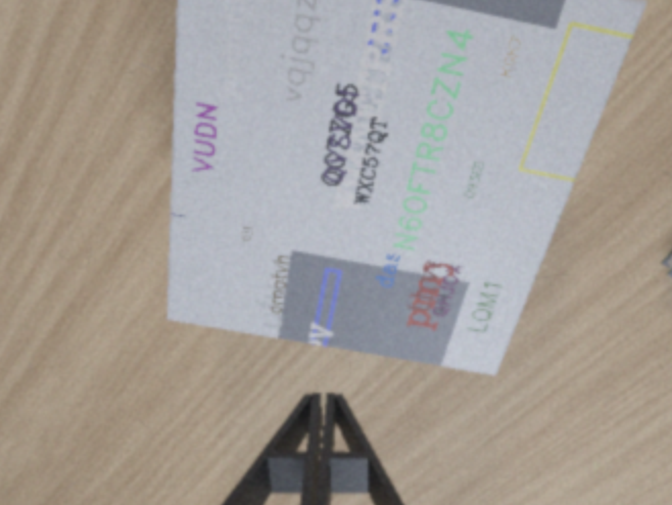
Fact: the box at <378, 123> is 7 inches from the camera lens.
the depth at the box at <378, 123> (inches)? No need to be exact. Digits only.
7
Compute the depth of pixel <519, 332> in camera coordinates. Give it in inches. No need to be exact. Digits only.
11
